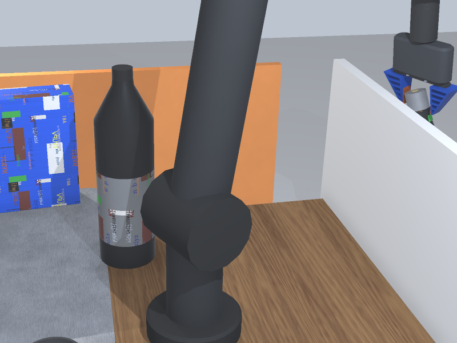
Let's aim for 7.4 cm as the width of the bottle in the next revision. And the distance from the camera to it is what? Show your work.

Physical size ≈ 8.5 cm
Edges: (96, 167), (153, 165)
Size in pixels = sqrt((153 - 96)^2 + (167 - 165)^2) = 57 px
Focal length ≈ 730 px
Depth = focal length * physical size / size in pixels = 730 * 8.5 / 57 = 108.9 cm
